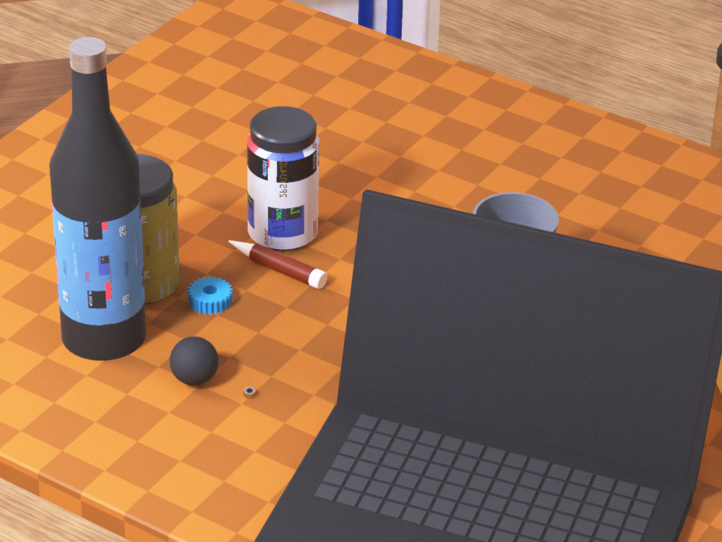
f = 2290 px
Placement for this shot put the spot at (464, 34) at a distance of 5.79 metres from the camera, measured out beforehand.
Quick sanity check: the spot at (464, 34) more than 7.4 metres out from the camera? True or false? False.
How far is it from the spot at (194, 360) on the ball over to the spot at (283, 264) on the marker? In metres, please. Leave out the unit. 0.25
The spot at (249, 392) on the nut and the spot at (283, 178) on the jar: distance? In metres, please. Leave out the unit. 0.3
